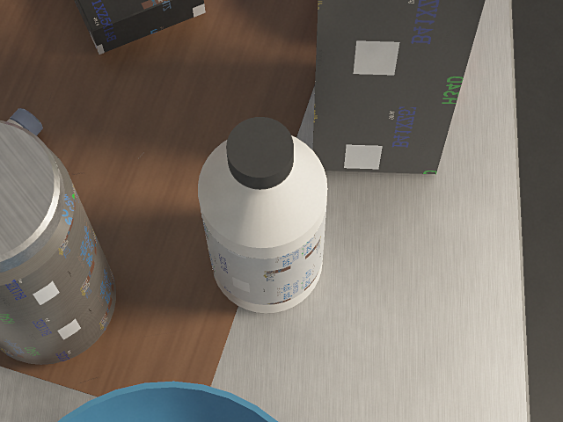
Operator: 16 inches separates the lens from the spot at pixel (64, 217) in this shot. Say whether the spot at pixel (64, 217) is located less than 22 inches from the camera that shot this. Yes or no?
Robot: Yes.
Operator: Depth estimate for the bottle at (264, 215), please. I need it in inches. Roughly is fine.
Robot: Relative to the camera, the bottle at (264, 215) sits at a depth of 17 inches.
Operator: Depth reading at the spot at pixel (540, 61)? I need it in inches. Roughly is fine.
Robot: Measured from the camera, the spot at pixel (540, 61) is 55 inches away.
